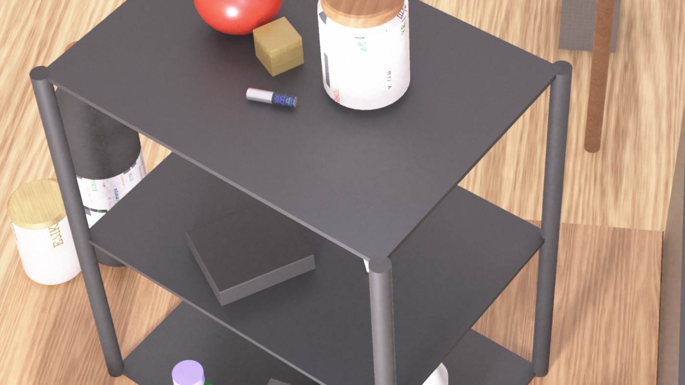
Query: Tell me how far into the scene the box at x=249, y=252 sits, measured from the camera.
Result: Depth: 1.65 metres.
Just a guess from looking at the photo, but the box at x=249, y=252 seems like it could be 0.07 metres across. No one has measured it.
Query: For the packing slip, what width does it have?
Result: I'd say 0.1 metres.
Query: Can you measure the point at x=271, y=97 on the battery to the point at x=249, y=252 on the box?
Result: Roughly 0.22 metres in a straight line.
